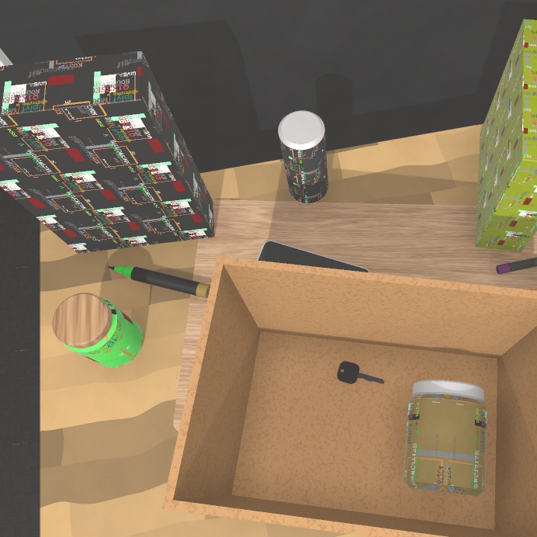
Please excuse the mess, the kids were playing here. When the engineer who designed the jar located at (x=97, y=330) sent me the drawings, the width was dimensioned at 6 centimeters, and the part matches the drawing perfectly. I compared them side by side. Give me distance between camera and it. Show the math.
Physical size = 6.0 cm (given)
Endpoints: (84, 356), (111, 303)
Apparent size = sqrt((111 - 84)^2 + (356 - 303)^2) = 59 px
Focal length: about 550 px
Distance = focal length * physical size / apparent size = 550 * 6.0 / 59 = 55.9 cm
